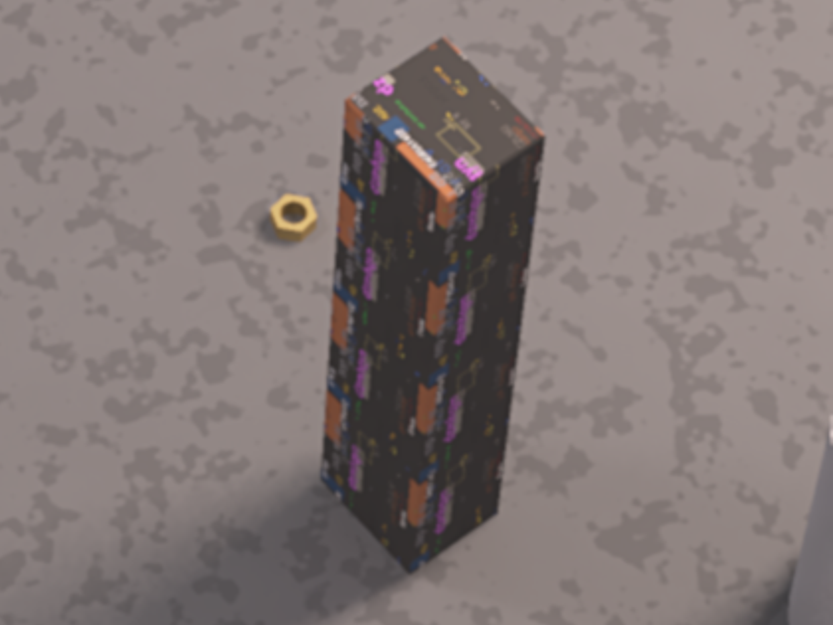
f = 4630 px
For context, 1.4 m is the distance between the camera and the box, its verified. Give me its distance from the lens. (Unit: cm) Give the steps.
Distance = 140.0 cm (from the question)
No estimate is needed, so the answer is 140.0 cm.
